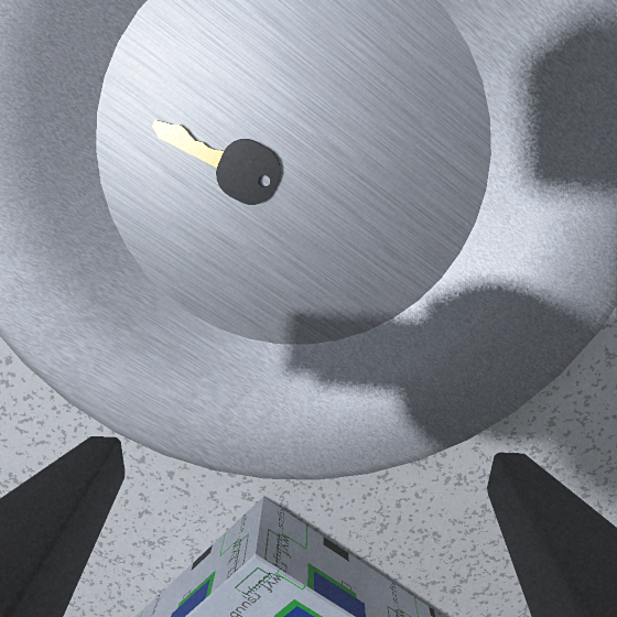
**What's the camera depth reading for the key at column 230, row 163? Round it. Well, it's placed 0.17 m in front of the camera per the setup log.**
0.17 m.

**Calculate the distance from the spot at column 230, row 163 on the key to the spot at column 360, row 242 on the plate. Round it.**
0.05 m.

